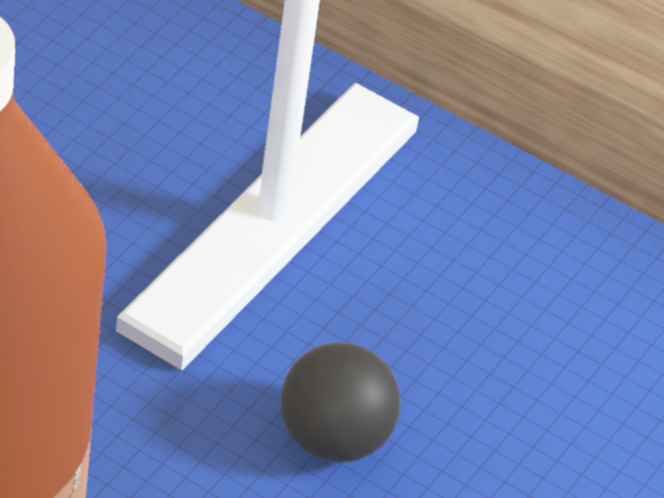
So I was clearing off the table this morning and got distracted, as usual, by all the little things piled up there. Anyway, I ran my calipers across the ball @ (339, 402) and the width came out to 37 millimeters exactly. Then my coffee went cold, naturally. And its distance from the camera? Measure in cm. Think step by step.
Real size = 3.7 cm (as stated)
Opposite edges: (297, 360), (382, 444)
Size in the image = sqrt((382 - 297)**2 + (444 - 360)**2) = 120 px
Focal length ~ 3220 px
Distance from the camera = focal length * real size / size in the image = 3220 * 3.7 / 120 = 99.3 cm
